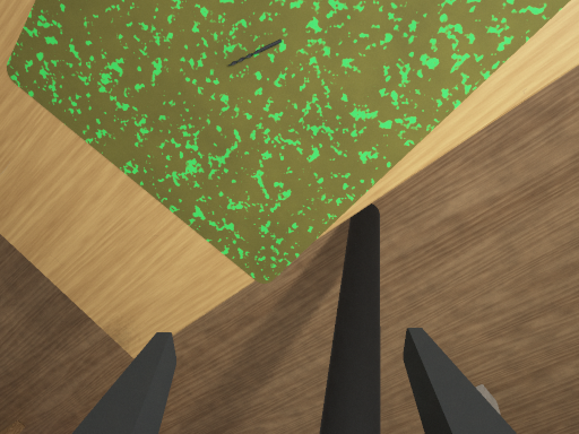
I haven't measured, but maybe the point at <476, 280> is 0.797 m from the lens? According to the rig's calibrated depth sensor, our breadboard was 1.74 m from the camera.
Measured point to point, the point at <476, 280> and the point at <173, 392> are 1.316 m apart.
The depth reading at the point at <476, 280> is 1.391 m.
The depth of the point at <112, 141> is 0.442 m.
